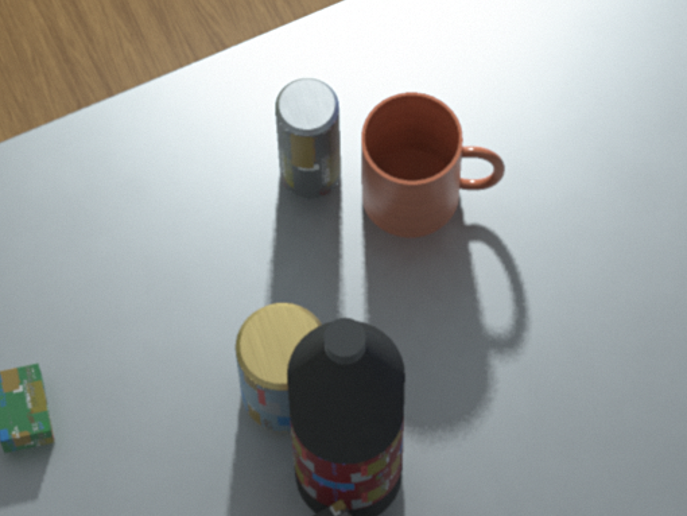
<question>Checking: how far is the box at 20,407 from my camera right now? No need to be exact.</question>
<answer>Around 2.2 m.</answer>
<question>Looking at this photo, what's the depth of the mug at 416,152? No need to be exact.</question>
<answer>Around 2.3 m.</answer>
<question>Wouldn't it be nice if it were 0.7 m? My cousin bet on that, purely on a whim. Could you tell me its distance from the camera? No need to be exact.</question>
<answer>Around 2.3 m.</answer>
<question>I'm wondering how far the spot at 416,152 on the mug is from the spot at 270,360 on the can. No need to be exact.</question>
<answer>Around 0.3 m.</answer>
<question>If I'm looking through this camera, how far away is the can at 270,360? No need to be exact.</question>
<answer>Around 2.1 m.</answer>
